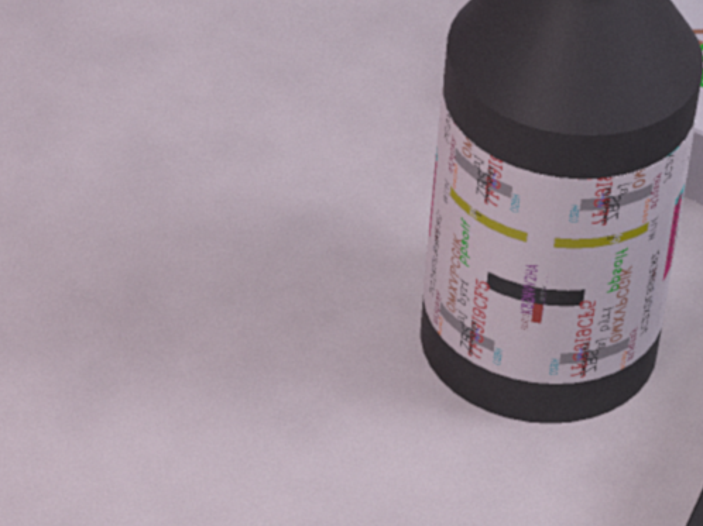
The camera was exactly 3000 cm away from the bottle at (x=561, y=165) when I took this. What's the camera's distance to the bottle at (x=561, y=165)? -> I think there's been a mix-up: it looks like 79 cm, not 3000 cm.
